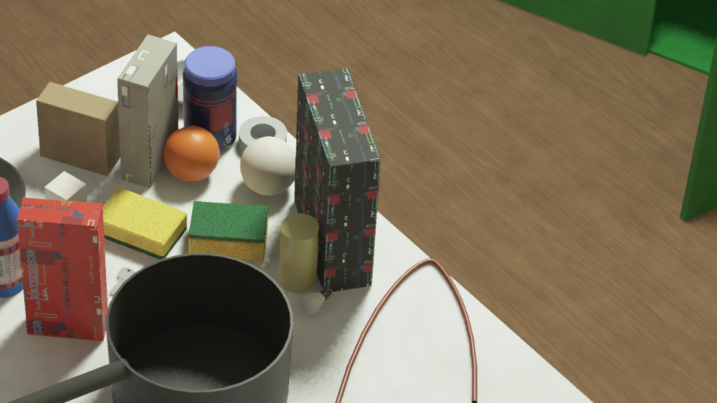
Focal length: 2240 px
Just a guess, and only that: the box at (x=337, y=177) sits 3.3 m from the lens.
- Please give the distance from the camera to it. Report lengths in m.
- about 2.45 meters
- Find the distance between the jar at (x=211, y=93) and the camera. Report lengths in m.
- about 2.66 meters
